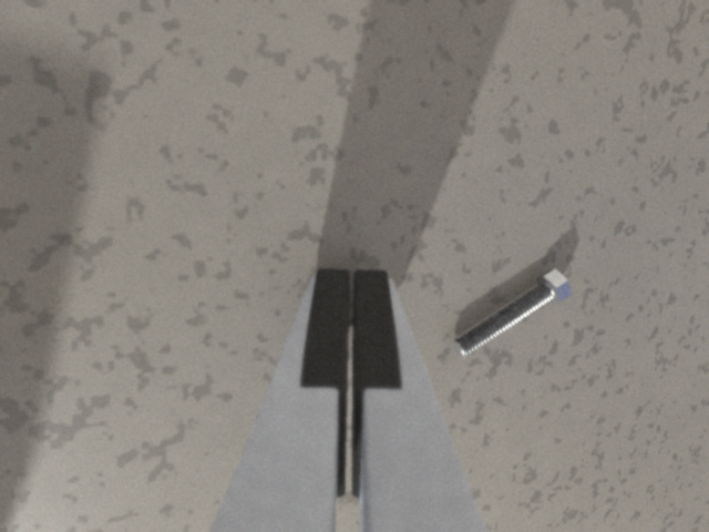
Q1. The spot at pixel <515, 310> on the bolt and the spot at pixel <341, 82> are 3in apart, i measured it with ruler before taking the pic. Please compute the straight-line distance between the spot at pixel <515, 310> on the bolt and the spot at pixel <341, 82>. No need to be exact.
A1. 3in

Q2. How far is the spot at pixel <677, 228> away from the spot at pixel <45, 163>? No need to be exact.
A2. 7in

